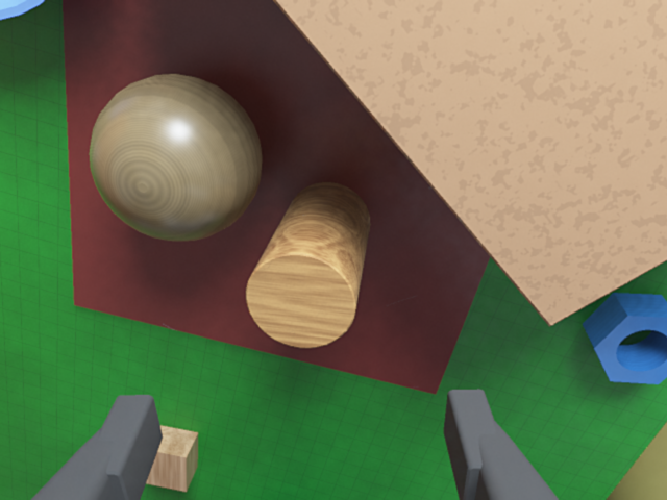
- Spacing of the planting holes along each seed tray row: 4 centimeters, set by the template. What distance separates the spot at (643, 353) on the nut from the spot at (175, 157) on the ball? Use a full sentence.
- As the crow flies, the spot at (643, 353) on the nut to the spot at (175, 157) on the ball is 23.8 centimeters.
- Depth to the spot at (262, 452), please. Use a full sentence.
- In camera coordinates, the spot at (262, 452) has a depth of 33.9 centimeters.
